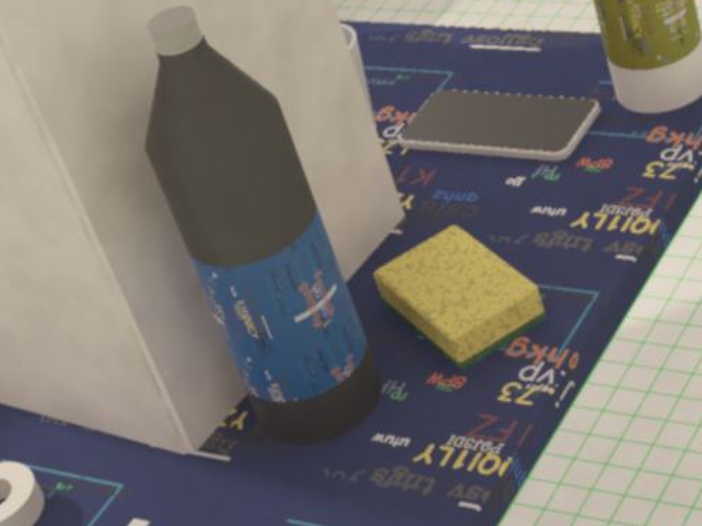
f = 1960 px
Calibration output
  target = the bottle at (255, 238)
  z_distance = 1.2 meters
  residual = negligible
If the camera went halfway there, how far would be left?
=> 0.6 meters
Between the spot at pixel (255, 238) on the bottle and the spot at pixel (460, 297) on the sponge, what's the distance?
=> 0.19 meters
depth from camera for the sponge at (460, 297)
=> 1.33 meters
